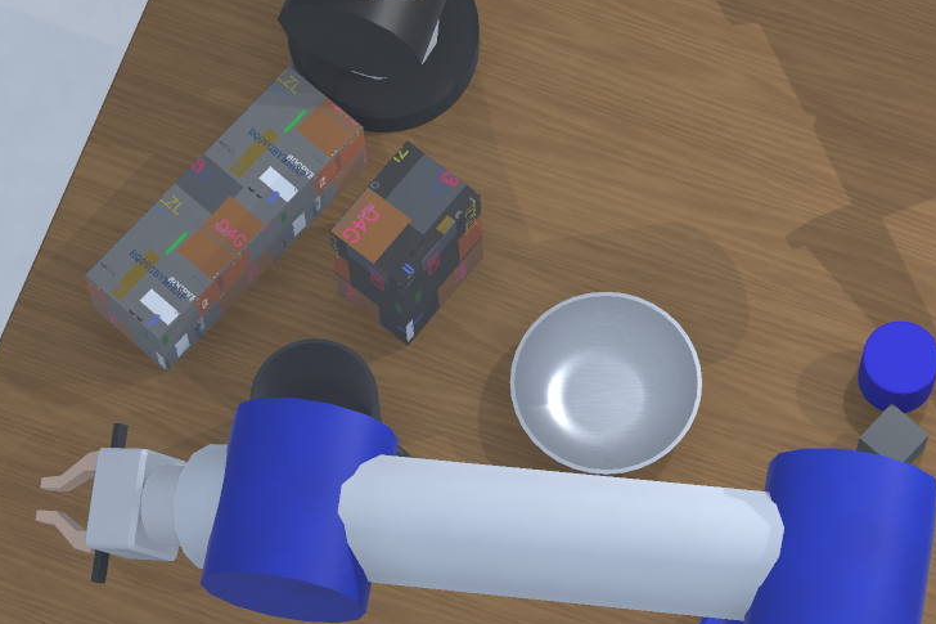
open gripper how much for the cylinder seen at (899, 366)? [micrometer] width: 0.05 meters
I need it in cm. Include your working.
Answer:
Actual size = 5.0 cm (as stated)
Answer: 5.0 cm
